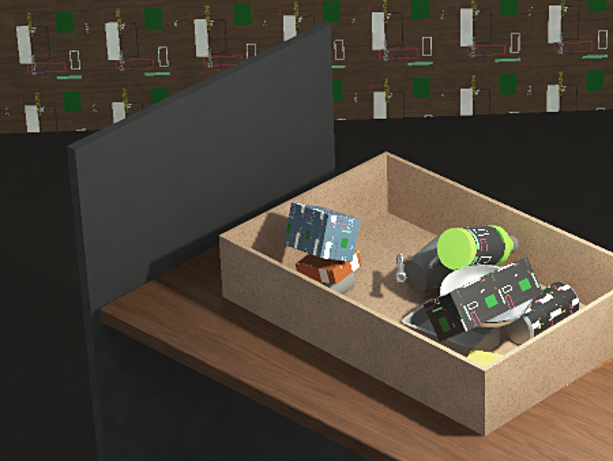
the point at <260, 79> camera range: 13.4 ft.
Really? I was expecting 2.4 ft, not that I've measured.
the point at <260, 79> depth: 13.4 ft.
